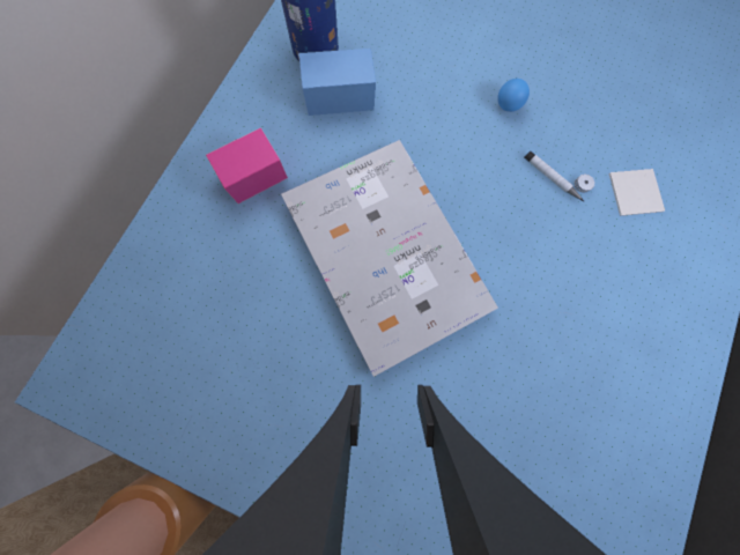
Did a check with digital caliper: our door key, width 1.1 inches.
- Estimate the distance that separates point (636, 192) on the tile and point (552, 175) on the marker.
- 4.8 inches
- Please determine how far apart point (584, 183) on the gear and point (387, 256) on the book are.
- 11.3 inches
